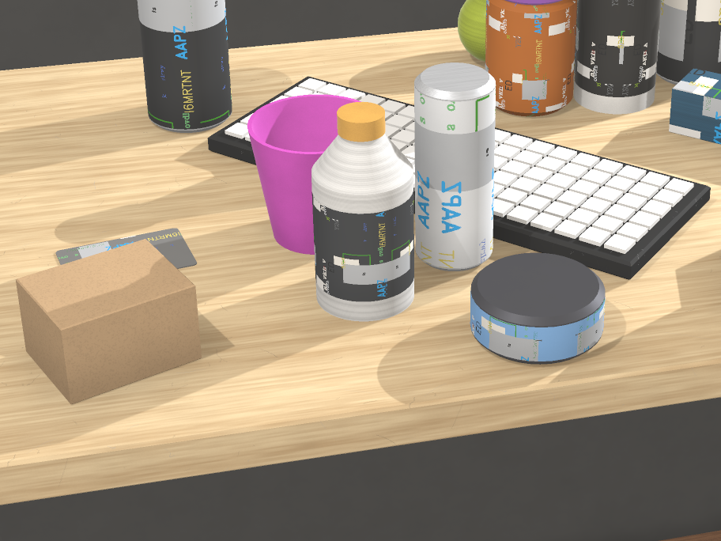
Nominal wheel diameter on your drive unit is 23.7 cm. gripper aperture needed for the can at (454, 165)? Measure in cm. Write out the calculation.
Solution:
Distance ≈ 112.1 cm
Endpoints: (415, 166), (493, 166)
Span in pixels = 493 - 415 = 78 px
Focal length ≈ 1700 px
True span = distance × span in pixels / focal length = 112.1 × 78 / 1700 = 5.1 cm
